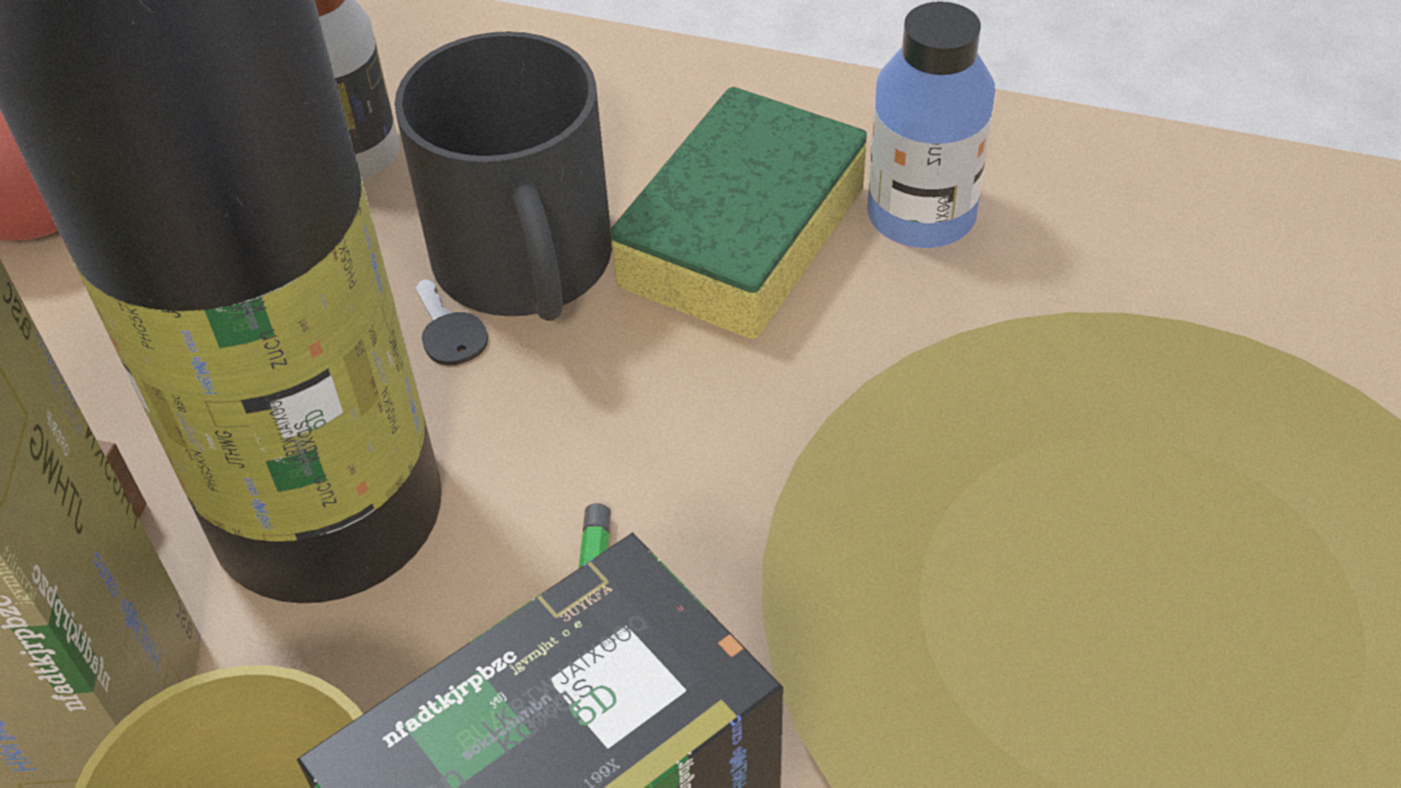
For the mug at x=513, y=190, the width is 3 in.
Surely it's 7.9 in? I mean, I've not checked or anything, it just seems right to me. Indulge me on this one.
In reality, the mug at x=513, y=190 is 3 in wide.
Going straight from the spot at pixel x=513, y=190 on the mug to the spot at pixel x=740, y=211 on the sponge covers 3.9 in.
